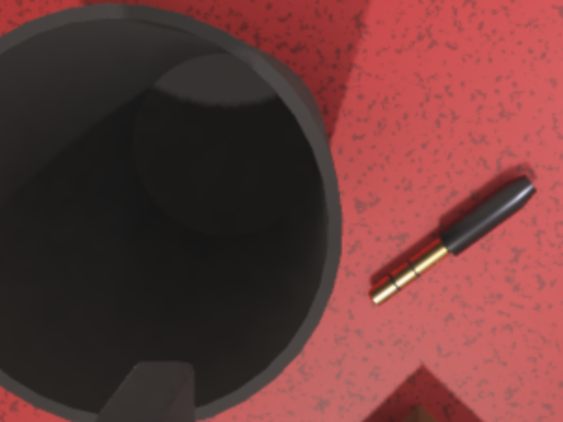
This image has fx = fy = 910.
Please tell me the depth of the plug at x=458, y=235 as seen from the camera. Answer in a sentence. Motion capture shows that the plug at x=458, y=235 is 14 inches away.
In camera coordinates, the plug at x=458, y=235 has a depth of 14 inches.
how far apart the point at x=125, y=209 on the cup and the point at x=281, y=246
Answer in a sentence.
In the real scene, the point at x=125, y=209 on the cup and the point at x=281, y=246 are separated by 2.5 inches, point to point.
